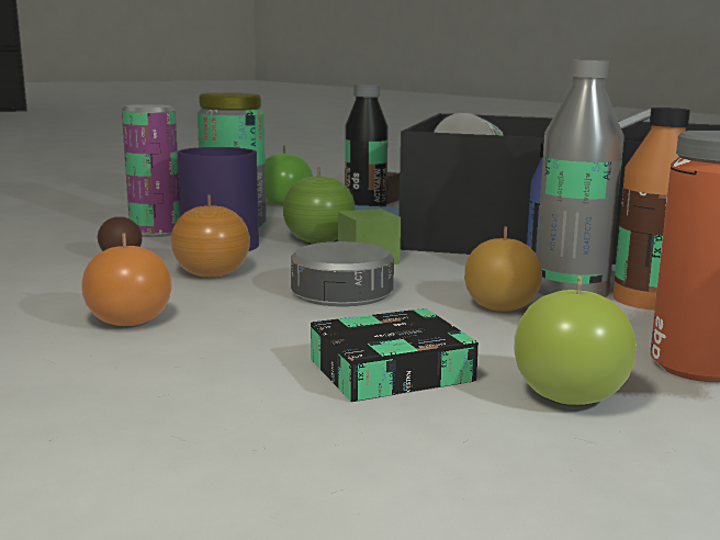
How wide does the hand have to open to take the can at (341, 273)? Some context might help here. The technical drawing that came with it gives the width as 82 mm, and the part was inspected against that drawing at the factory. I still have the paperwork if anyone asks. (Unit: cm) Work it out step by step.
True size ≈ 8.2 cm (as stated)
No estimate is needed, so the answer is 8.2 cm.
